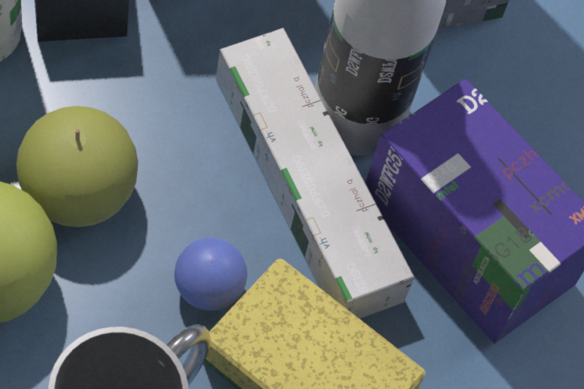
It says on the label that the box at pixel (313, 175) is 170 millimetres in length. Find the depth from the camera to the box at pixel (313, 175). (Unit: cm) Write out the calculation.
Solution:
True span ≈ 17.0 cm (from the question)
Edges: (241, 42), (381, 310)
Span in the image = √((381 − 241)² + (310 − 42)²) = 302 px
Focal length ≈ 1790 px
Distance from the camera = focal length × true span ÷ span in the image = 1790 × 17.0 ÷ 302 = 100.8 cm
